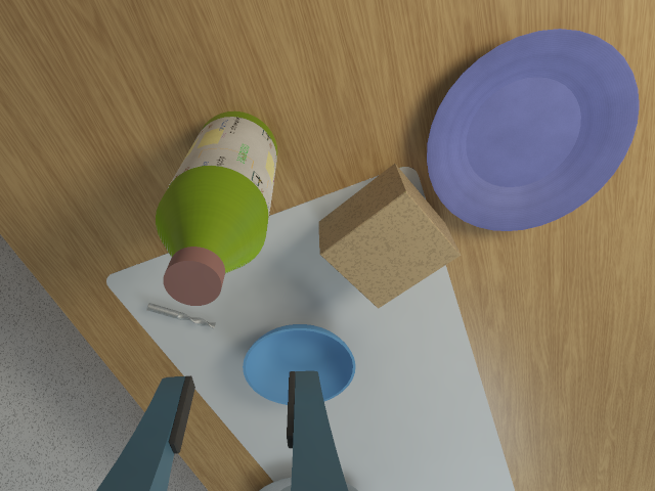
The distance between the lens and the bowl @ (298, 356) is 20.8 inches.
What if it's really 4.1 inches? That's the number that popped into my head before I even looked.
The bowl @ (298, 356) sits 20.8 inches from the camera.
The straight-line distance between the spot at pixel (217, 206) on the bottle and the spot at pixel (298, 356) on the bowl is 12.2 inches.
